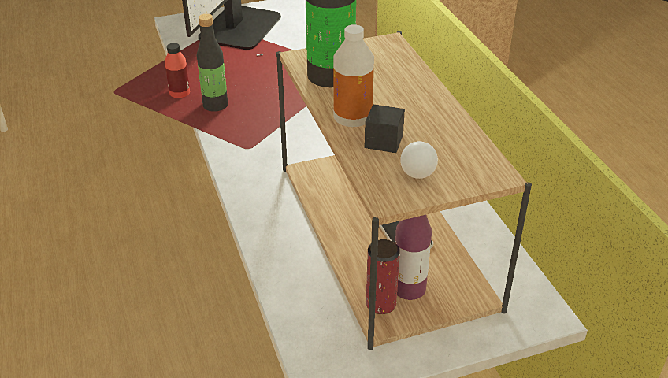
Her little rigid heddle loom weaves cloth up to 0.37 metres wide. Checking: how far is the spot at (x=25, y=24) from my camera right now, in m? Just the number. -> 3.8
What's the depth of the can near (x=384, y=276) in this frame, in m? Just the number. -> 1.3
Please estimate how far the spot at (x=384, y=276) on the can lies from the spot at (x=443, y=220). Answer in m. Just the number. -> 0.3
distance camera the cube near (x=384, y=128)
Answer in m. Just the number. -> 1.2
